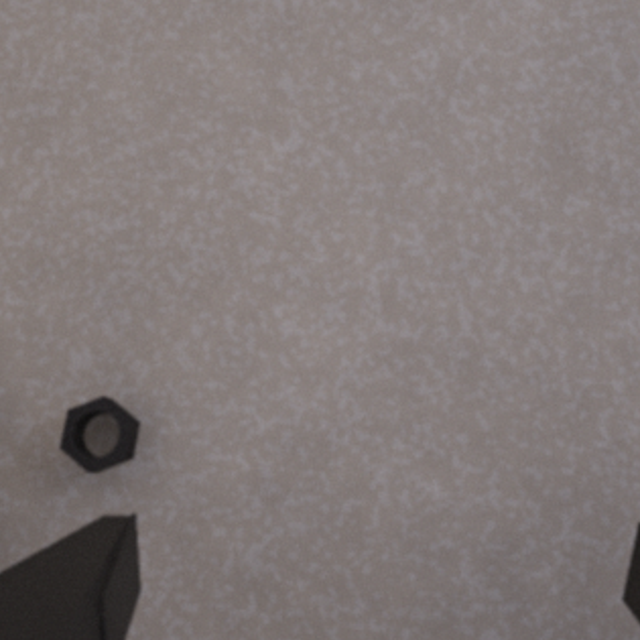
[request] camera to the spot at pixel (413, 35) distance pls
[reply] The depth is 18.5 centimetres.
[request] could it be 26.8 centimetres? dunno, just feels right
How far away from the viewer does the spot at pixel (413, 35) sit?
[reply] About 18.5 centimetres from the camera.
